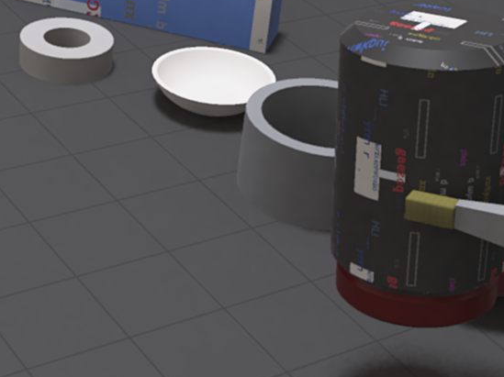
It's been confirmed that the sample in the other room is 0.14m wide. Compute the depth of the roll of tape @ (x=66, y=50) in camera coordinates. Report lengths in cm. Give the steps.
Actual size ≈ 6.1 cm
Endpoints: (20, 51), (112, 51)
Size in pixels = 112 - 20 = 92 px
Focal length ≈ 1300 px
Depth = focal length * actual size / size in pixels = 1300 * 6.1 / 92 = 86.2 cm
